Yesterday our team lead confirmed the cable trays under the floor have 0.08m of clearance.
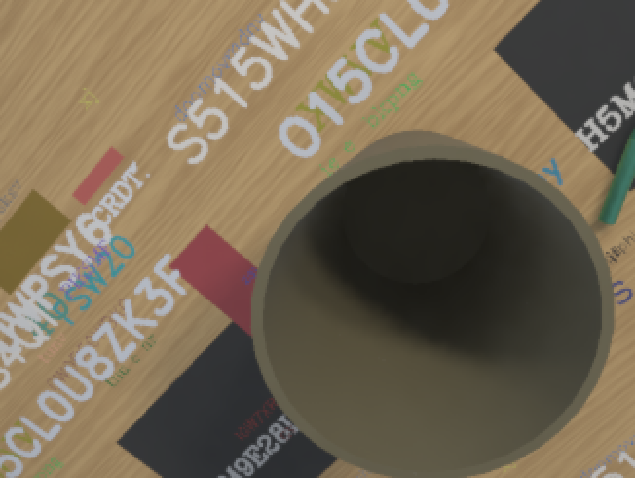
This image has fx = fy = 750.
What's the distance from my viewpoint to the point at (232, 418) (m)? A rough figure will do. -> 0.32
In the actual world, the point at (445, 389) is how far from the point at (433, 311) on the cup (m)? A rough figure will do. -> 0.05
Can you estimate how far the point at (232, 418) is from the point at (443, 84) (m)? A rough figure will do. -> 0.16
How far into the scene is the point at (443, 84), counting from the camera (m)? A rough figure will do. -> 0.27
